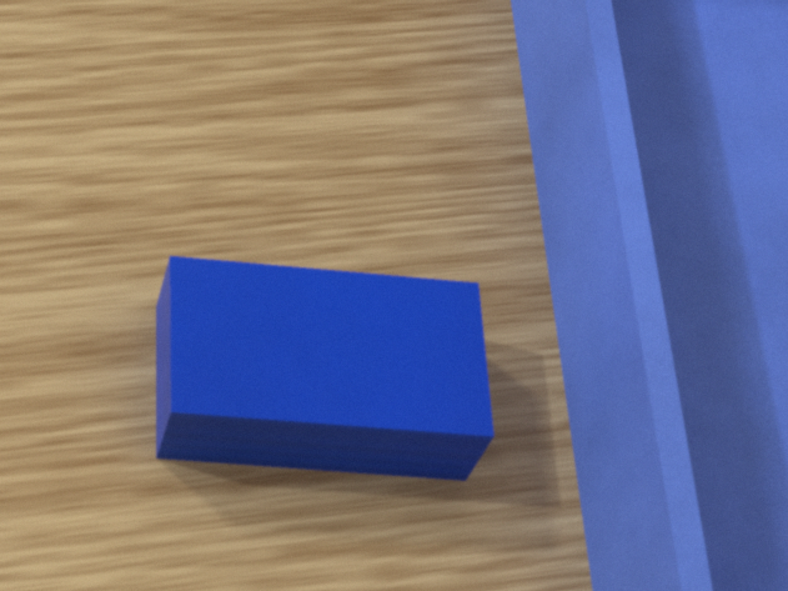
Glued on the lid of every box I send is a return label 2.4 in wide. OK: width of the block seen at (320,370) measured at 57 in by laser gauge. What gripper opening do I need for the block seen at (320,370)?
About 1.8 in, going by the photo. Is 57 in a typo?

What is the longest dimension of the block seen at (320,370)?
About 3 in.

